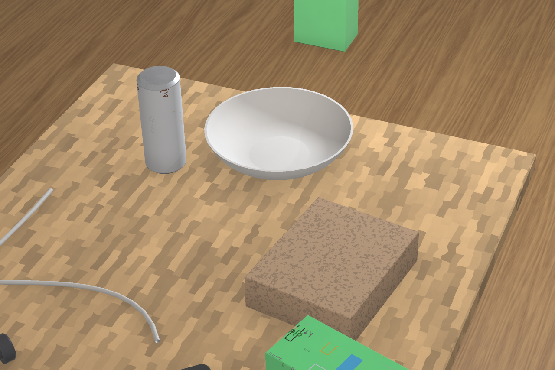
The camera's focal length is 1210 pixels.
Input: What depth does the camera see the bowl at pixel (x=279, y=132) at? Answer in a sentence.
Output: Its depth is about 1.6 meters.
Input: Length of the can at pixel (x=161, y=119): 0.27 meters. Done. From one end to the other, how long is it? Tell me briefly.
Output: 0.27 meters end to end.
